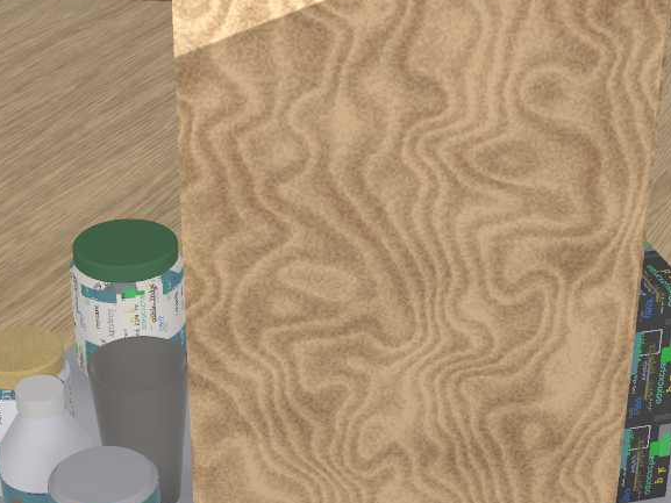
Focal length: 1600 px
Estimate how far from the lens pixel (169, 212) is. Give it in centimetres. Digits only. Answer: 303.8
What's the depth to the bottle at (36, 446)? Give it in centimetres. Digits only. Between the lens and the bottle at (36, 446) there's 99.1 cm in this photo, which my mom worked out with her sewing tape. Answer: 99.1
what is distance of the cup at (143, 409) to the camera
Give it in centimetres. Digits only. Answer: 106.6
